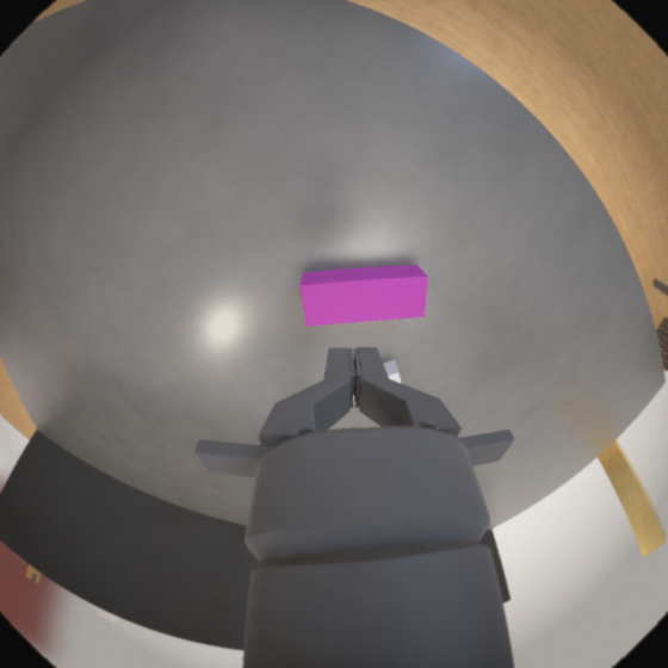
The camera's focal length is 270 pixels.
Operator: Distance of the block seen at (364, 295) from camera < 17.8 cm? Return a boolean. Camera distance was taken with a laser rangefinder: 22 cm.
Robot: false
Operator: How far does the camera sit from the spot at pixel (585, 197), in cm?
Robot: approximately 18.3 cm
